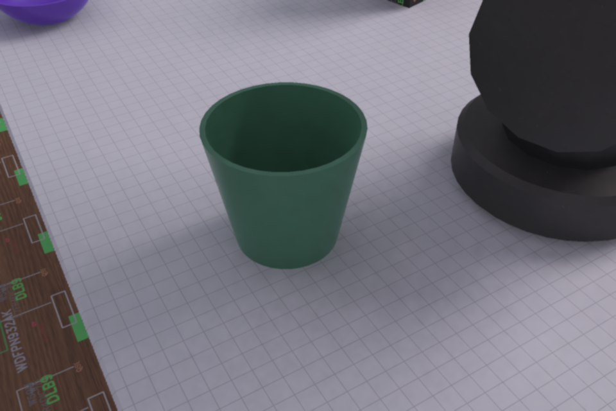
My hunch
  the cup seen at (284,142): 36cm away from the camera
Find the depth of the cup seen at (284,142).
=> 37.6cm
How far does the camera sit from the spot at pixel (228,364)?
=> 30.6cm
